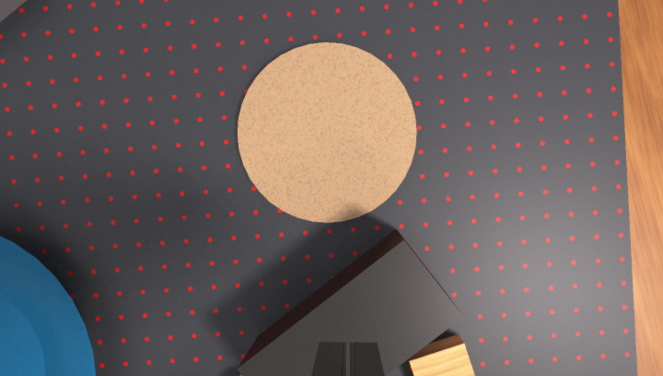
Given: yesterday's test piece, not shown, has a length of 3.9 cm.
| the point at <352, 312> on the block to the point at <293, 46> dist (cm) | 14.2 |
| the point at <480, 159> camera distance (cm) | 29.1 |
